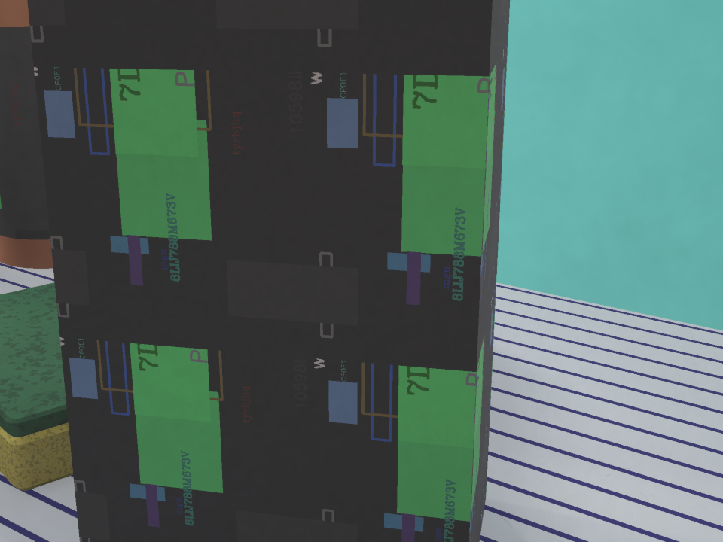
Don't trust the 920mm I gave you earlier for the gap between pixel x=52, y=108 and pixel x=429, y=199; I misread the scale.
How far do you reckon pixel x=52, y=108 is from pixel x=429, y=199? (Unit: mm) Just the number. 83
